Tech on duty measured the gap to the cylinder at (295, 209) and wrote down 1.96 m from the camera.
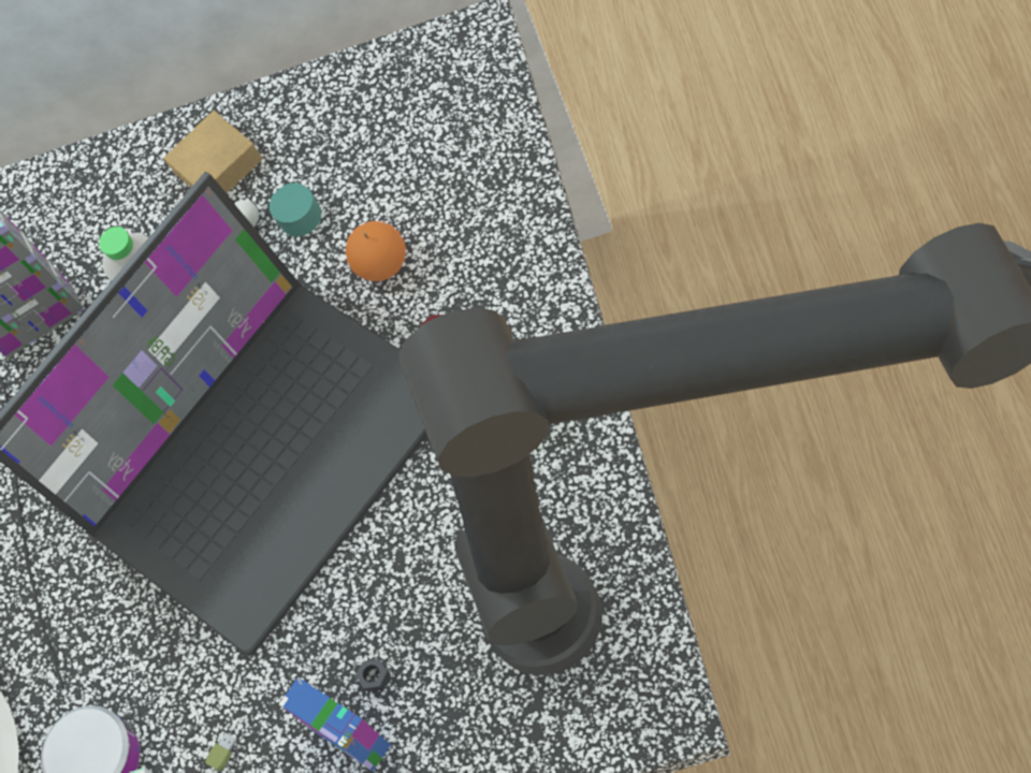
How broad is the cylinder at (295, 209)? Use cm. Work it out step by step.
Distance = 196.0 cm (your figure)
Edges: (277, 221), (314, 197)
Span in pixels = √((314 − 277)² + (221 − 197)²) = 44 px
Focal length ≈ 1940 px
Real span = distance × span in pixels ÷ focal length = 196.0 × 44 ÷ 1940 = 4.4 cm
